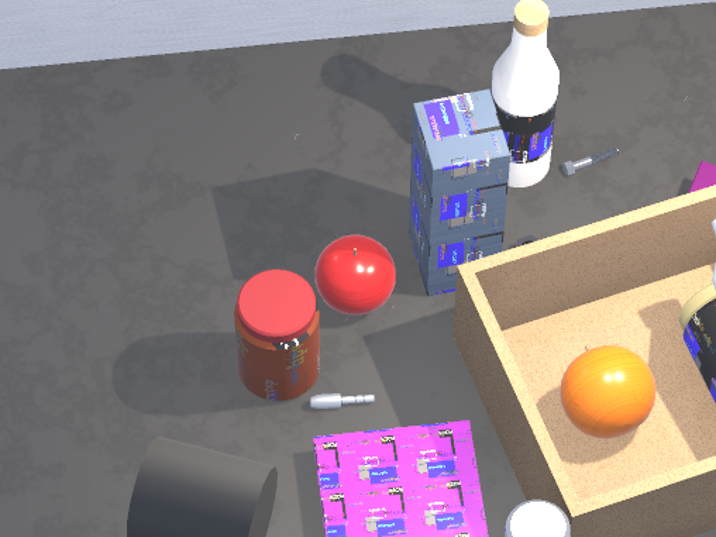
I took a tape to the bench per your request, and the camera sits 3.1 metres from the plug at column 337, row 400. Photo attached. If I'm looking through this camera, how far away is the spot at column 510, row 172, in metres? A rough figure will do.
3.2 metres from the camera.

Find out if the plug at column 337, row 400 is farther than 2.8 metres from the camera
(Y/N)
Y

